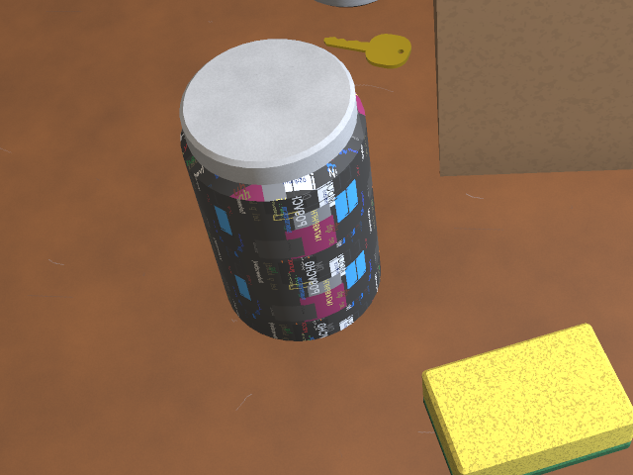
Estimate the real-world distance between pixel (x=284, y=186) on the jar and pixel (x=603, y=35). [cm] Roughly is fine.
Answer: About 19 cm.
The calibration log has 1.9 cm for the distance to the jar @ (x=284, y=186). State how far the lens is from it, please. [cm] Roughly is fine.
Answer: That 1.9 cm doesn't fit this picture. I'd estimate 45 cm.
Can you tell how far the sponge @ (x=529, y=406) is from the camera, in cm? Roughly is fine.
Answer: That's 48 cm.
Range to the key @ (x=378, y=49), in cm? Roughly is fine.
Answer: 67 cm.
